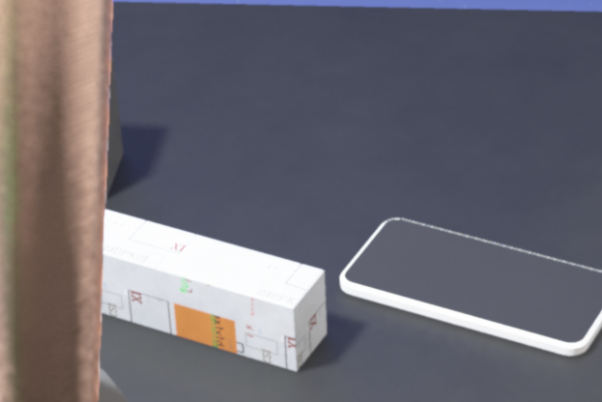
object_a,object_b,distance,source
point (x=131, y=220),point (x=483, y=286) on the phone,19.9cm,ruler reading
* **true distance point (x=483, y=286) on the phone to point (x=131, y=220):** 19.9cm
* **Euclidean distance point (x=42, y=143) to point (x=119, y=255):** 40cm
